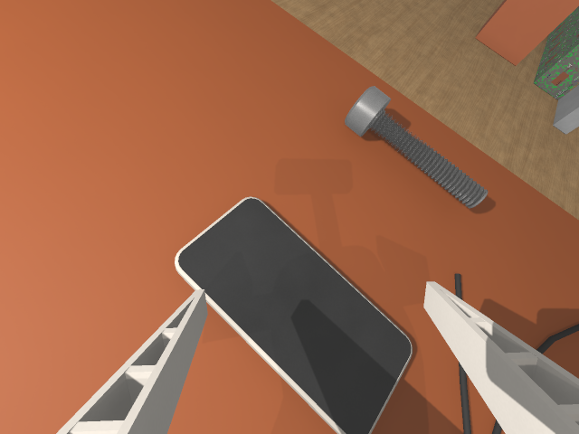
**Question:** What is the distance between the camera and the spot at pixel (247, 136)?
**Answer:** 24.3 cm.

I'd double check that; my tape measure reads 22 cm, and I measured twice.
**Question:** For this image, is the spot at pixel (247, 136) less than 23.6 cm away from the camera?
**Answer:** Yep.

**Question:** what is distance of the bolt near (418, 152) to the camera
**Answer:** 23.1 cm.

